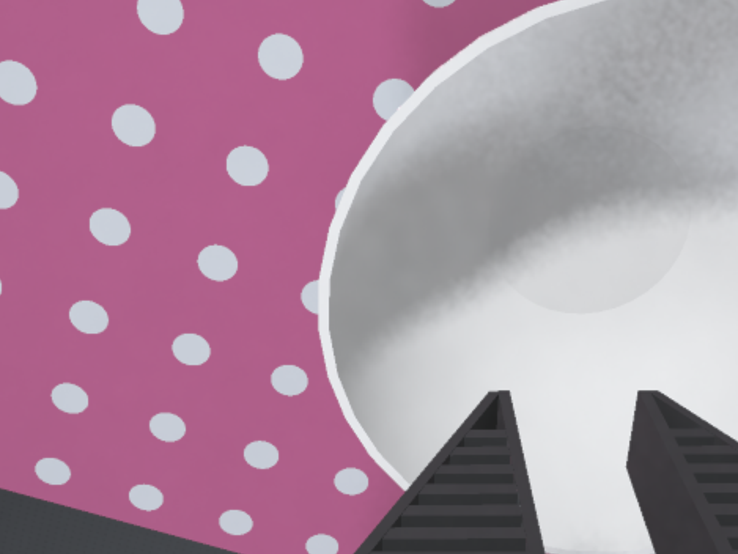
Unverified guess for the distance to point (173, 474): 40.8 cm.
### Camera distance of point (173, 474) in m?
0.357

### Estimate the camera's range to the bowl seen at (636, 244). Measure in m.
0.292

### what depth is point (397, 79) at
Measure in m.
0.274

